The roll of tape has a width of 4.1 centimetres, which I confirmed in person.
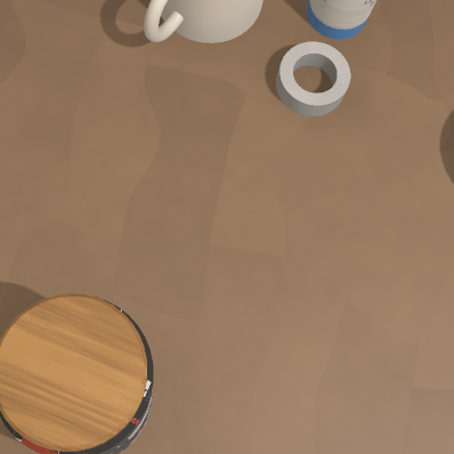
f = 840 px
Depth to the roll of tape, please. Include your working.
Actual size = 4.1 cm, as given
Opposite edges: (280, 63), (343, 94)
Size in the image = √((343 - 280)² + (94 - 63)²) = 70 px
Distance = focal length × actual size / size in the image = 840 × 4.1 / 70 = 49.2 cm
